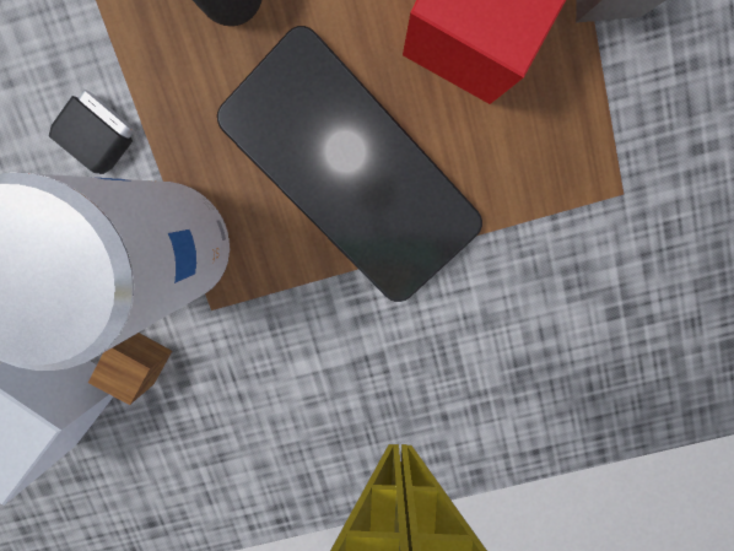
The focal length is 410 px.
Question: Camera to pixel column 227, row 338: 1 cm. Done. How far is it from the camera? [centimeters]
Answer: 1 cm can't be right. It looks like about 27.1 cm.

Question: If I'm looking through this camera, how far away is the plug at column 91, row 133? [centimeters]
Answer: 23.5 cm

